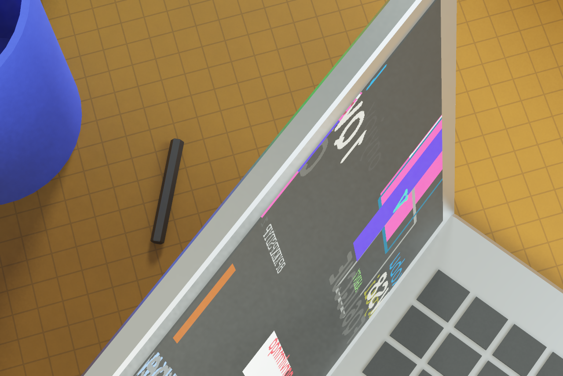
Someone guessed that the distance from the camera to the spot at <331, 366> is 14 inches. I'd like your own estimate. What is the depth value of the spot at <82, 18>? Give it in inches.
Approximately 21.8 inches
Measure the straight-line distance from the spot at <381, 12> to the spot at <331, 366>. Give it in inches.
Approximately 7.5 inches
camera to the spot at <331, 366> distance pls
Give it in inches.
Approximately 18.9 inches
